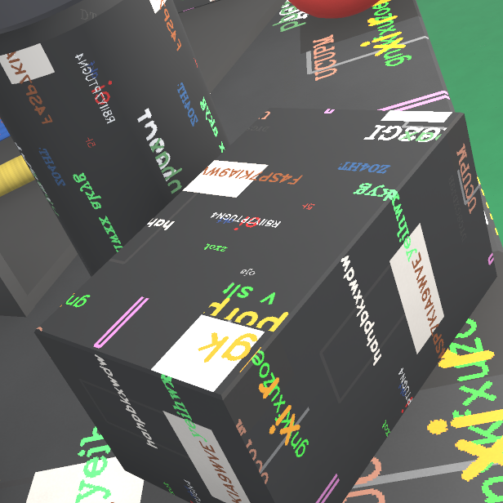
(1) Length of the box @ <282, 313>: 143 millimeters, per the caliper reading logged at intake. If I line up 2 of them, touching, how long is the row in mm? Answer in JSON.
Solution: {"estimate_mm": 286}
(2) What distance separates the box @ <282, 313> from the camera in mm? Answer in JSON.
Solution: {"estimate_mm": 204}
